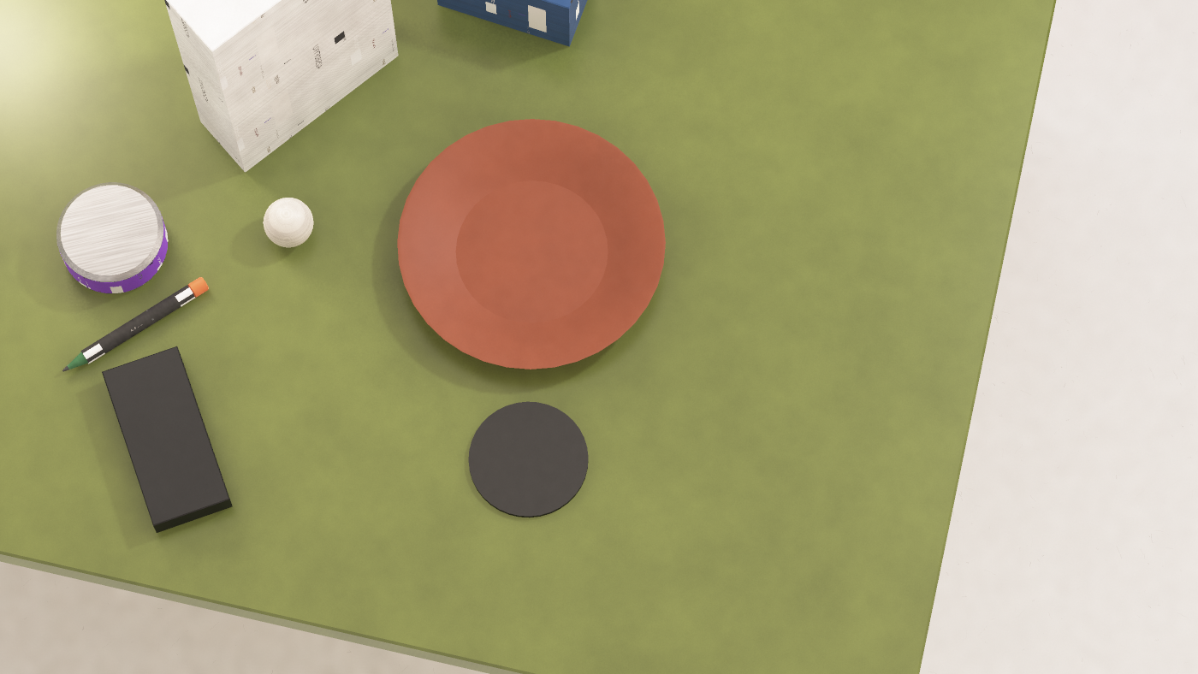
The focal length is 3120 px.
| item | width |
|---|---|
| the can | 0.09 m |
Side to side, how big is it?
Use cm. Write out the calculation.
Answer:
Physical size ~ 9.0 cm (from the question)
Answer: 9.0 cm
